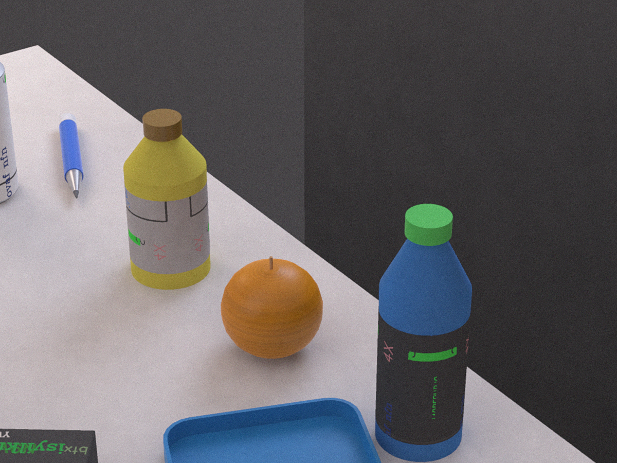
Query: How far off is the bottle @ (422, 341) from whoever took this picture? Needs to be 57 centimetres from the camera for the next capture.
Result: around 95.1 centimetres
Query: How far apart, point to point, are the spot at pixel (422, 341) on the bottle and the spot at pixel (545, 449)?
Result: around 13.5 centimetres
